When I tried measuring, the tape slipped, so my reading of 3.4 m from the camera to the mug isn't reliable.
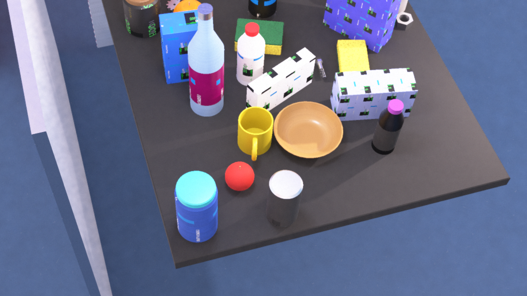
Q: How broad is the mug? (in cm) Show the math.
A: Depth ≈ 159.2 cm
Edge pixels: (238, 132), (271, 135)
Size in pixels = √((271 − 238)² + (135 − 132)²) = 33 px
Focal length ≈ 750 px
Real size = depth × size in pixels / focal length = 159.2 × 33 / 750 = 7.0 cm
